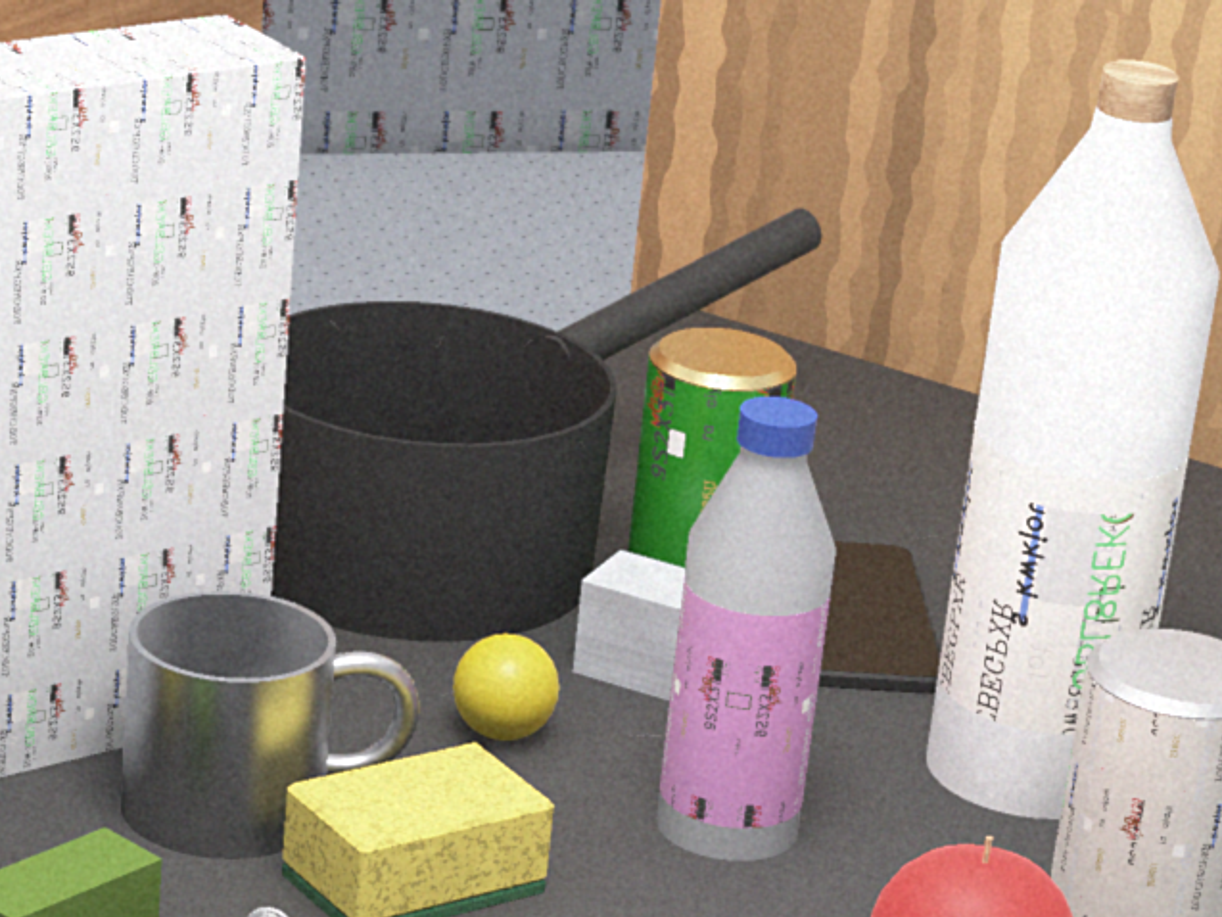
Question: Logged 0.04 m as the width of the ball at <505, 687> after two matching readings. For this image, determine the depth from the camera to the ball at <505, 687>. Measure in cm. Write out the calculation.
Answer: Physical size ≈ 4.0 cm (as stated)
Edge pixels: (453, 687), (557, 687)
Size in the image = 557 - 453 = 104 px
Focal length ≈ 4050 px
Depth = focal length · physical size / size in the image = 4050 · 4.0 / 104 = 155.8 cm
